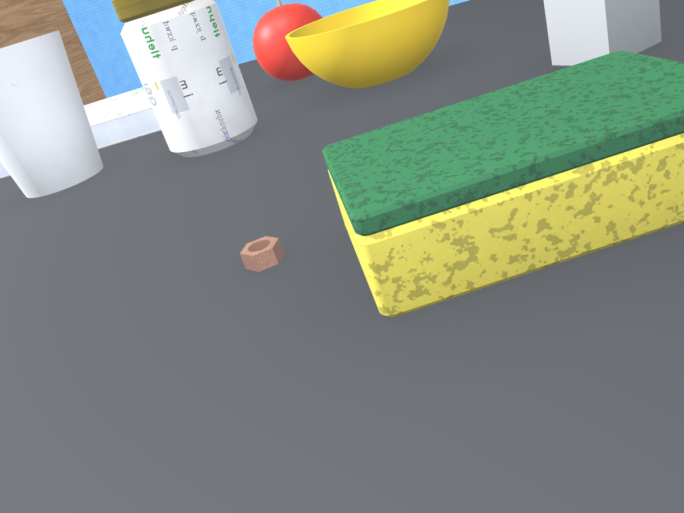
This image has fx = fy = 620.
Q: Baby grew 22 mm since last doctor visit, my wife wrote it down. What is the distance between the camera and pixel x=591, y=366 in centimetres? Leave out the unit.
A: 13
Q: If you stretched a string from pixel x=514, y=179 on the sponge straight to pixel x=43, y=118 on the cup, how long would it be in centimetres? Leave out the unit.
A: 34.8
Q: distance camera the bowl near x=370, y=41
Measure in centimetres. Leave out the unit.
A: 39.1
